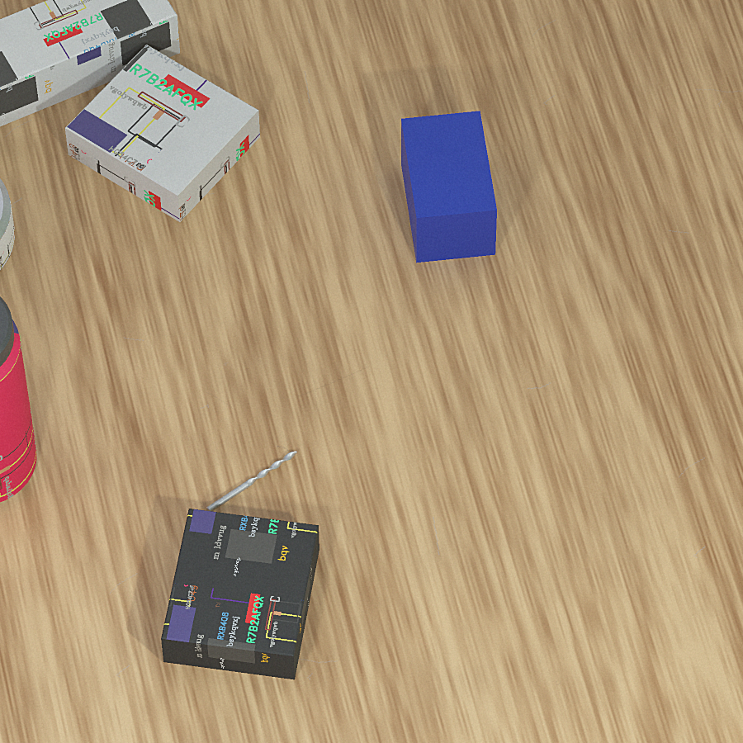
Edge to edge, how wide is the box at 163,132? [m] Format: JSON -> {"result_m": 0.09}
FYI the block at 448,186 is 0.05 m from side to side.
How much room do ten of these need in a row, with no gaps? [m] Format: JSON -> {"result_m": 0.5}
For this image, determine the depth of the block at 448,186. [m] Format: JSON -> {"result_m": 2.17}
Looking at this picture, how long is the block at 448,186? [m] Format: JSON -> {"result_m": 0.08}
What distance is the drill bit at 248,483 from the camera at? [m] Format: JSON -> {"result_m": 2.11}
